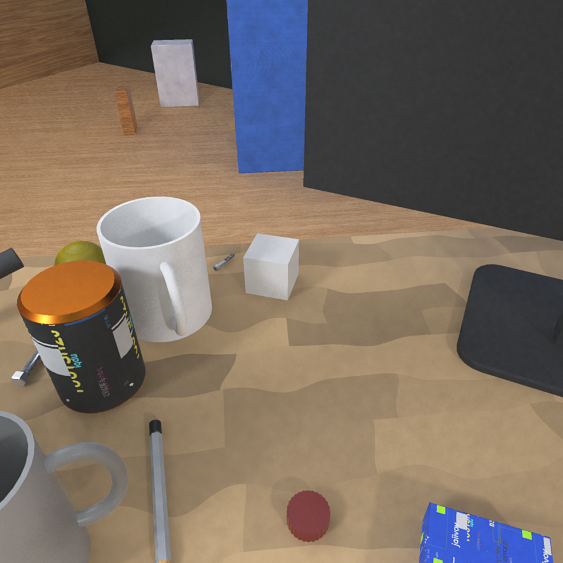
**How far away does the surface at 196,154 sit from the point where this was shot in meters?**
2.421

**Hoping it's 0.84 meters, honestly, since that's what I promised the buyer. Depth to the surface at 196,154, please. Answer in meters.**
2.421

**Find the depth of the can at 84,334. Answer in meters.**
0.341

